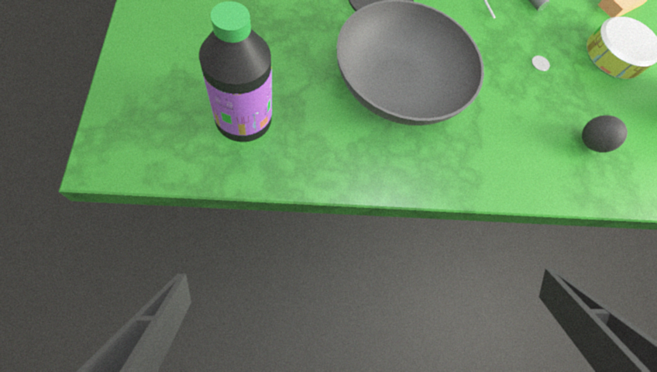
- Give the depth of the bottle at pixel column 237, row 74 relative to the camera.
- 0.328 meters
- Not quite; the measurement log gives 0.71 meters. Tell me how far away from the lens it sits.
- 0.71 meters
